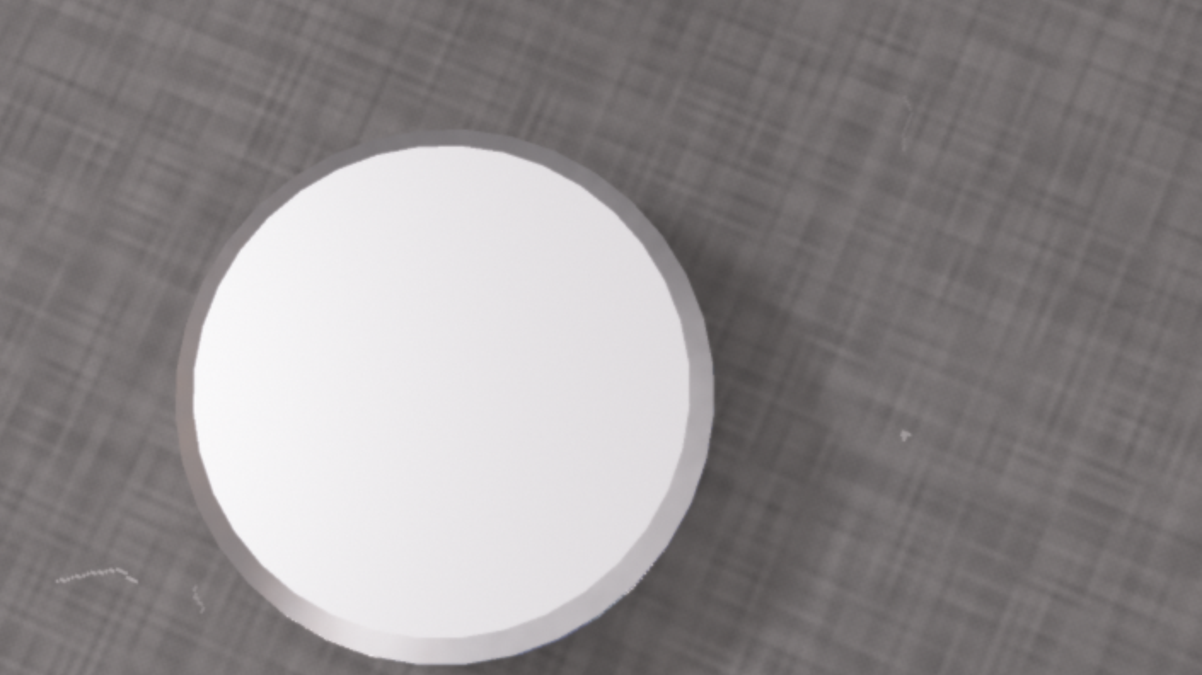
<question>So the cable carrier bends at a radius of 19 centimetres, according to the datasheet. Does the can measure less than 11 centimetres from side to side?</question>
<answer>Yep</answer>
